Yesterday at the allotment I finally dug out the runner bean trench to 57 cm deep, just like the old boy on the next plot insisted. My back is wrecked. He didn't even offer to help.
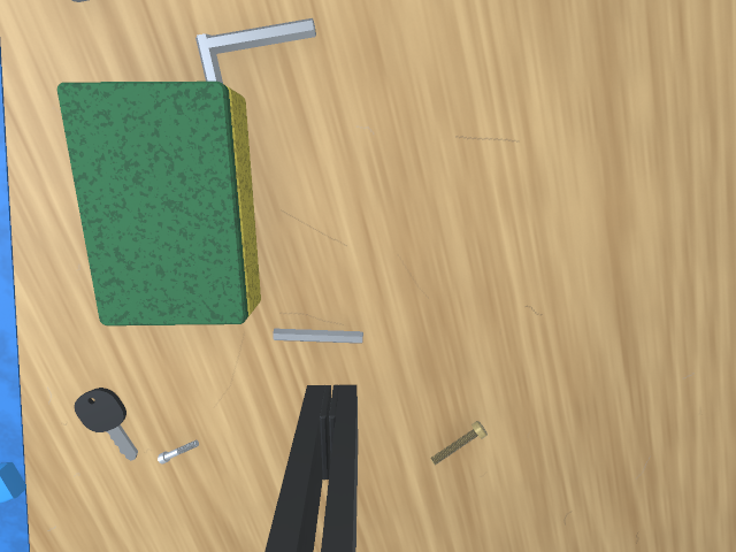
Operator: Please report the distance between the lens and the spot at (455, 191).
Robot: Its depth is about 20.6 cm.
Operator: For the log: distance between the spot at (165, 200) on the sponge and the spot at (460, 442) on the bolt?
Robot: Straight line: 20.1 cm.
